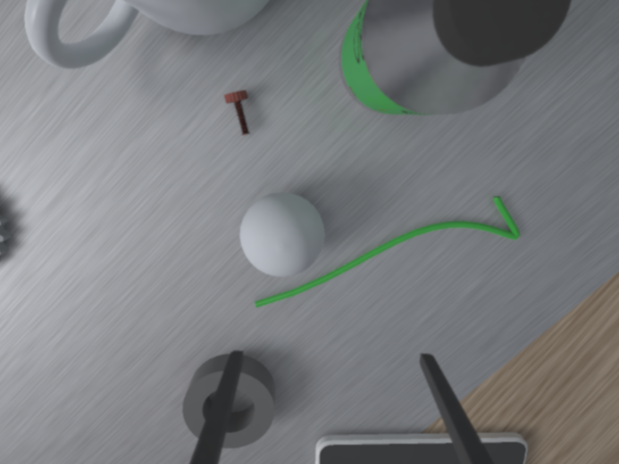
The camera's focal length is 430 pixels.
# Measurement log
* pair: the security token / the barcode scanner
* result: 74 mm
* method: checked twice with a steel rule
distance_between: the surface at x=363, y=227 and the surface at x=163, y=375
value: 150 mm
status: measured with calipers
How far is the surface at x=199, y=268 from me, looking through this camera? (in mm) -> 241
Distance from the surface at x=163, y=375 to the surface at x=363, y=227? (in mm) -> 150
